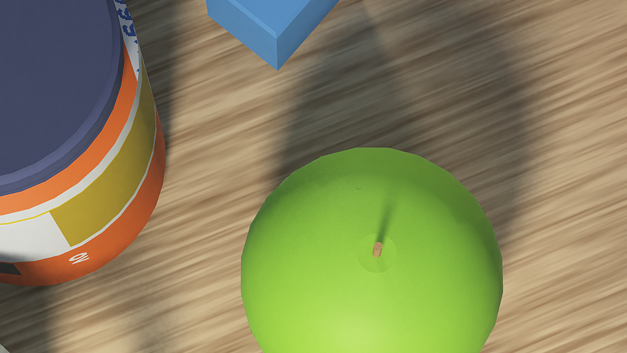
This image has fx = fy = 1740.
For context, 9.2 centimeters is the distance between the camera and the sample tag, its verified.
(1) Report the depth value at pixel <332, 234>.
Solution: Approx. 51.9 centimeters.
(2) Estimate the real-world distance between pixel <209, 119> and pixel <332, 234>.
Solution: Approx. 10.3 centimeters.
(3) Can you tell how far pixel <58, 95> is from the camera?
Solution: Approx. 47.1 centimeters.
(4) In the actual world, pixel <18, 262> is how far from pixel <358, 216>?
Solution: Approx. 11 centimeters.
